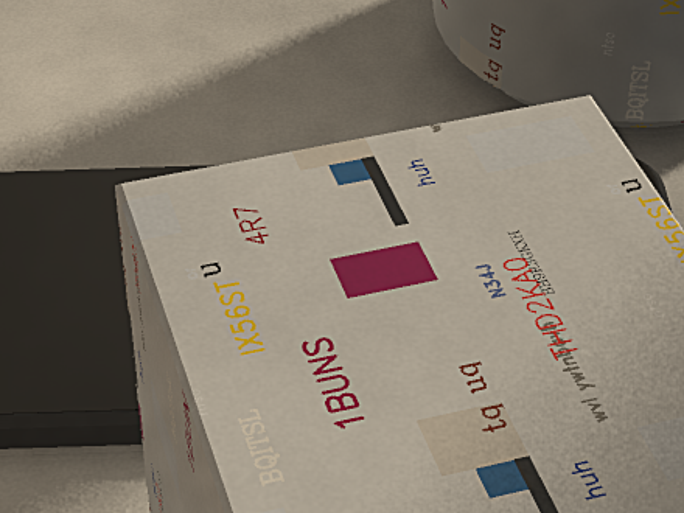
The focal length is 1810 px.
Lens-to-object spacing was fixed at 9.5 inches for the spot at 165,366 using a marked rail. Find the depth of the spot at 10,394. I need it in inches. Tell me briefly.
12.9 inches from the camera.
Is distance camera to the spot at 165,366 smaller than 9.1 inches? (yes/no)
No.
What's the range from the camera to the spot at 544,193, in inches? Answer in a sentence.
The camera is 10.1 inches from the spot at 544,193.
